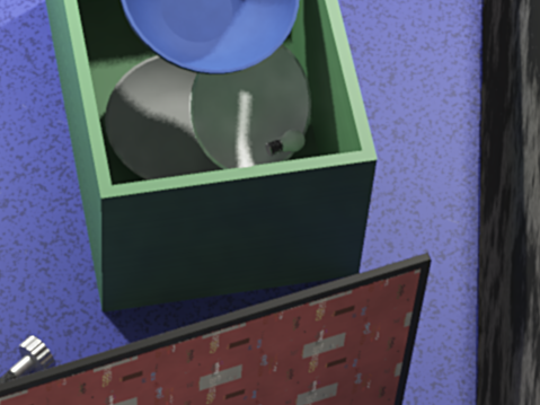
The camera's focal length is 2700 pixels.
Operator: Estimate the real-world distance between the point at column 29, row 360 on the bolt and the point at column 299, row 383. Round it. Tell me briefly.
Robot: They're about 0.4 metres apart.
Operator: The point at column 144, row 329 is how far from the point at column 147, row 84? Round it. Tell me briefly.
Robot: About 0.3 metres.
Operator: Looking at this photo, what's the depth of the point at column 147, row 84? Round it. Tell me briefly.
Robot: Approximately 2.8 metres.
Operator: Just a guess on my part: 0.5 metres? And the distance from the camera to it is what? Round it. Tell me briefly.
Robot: Roughly 2.8 metres.
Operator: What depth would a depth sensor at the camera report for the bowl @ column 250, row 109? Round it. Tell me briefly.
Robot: I'd estimate 2.7 metres.
